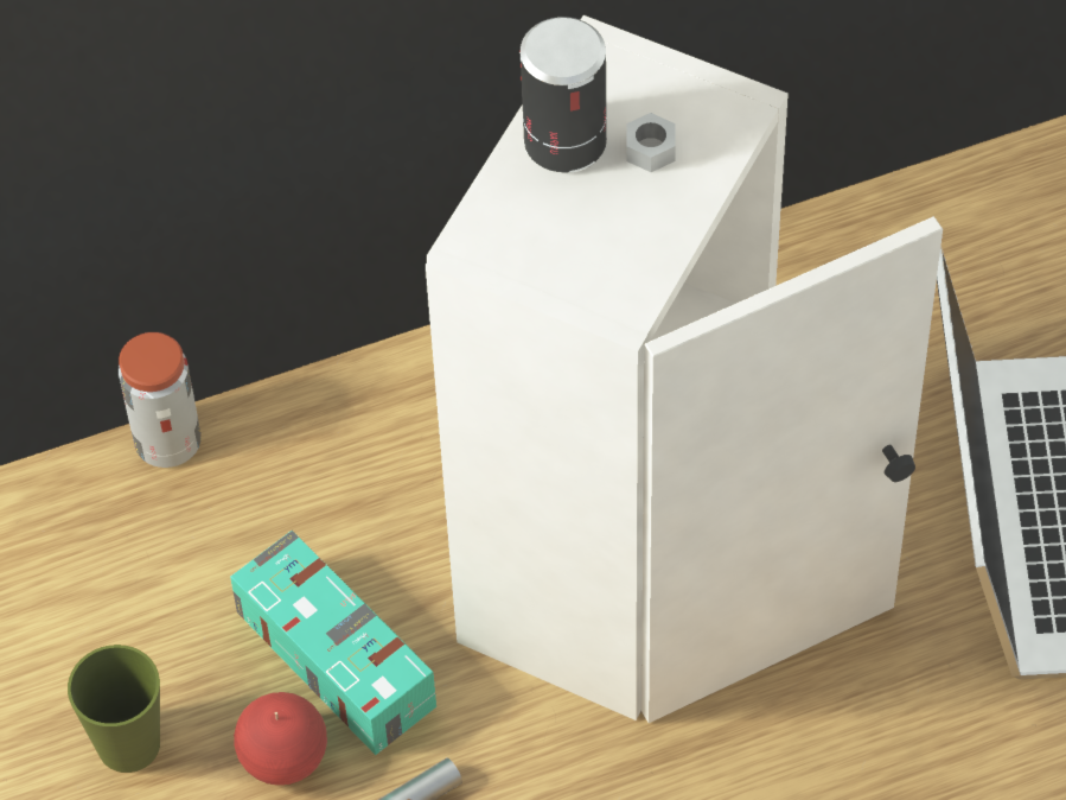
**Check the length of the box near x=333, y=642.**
0.21 m or so.

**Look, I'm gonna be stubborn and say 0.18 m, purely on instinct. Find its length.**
It comes to about 0.21 m.

